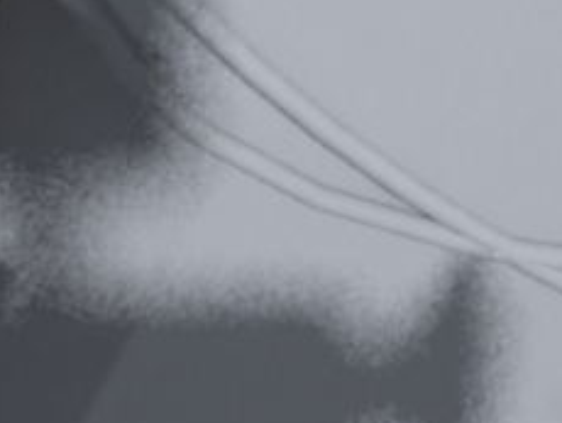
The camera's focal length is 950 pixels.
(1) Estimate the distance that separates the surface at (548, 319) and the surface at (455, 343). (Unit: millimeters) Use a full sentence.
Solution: Measured in 3D, the distance from the surface at (548, 319) to the surface at (455, 343) is 20 mm.
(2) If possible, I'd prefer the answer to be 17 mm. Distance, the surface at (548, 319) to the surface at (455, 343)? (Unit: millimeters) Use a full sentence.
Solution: The distance from the surface at (548, 319) to the surface at (455, 343) is 20 mm.
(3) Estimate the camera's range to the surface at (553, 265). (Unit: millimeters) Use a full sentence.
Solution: The depth of the surface at (553, 265) is 186 mm.
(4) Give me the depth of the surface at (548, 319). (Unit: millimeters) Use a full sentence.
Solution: The z-distance from the camera to the surface at (548, 319) is 198 mm.
